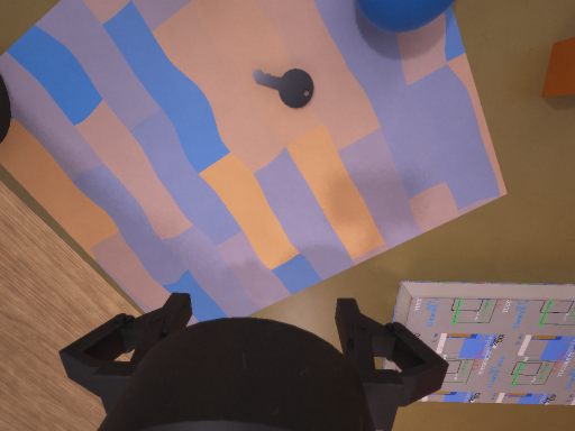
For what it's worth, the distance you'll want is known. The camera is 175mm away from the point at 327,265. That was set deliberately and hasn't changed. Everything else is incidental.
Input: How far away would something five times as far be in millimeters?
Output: 875mm
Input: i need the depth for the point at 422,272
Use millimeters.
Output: about 176mm
